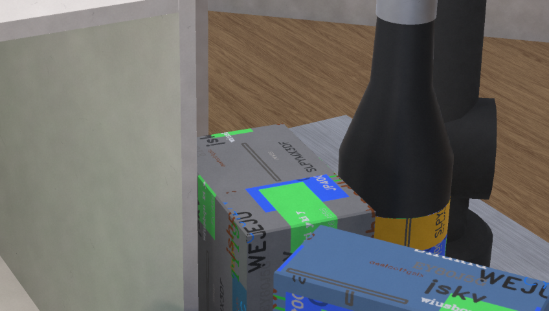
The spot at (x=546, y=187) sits 114in from the camera.
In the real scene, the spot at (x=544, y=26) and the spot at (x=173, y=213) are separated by 135in, point to point.
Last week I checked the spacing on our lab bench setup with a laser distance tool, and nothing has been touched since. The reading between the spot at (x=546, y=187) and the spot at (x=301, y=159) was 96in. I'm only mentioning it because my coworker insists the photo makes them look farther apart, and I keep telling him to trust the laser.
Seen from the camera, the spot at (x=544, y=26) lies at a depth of 149in.
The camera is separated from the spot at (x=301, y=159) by 22in.
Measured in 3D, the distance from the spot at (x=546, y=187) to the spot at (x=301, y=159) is 96in.
